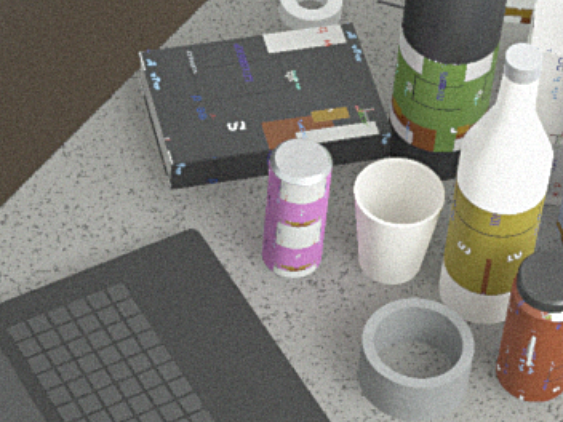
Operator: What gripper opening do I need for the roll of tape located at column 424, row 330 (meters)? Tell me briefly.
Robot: 0.09 metres wide.
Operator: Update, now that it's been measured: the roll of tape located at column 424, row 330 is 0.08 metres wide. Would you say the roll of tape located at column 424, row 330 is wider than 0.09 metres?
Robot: nope
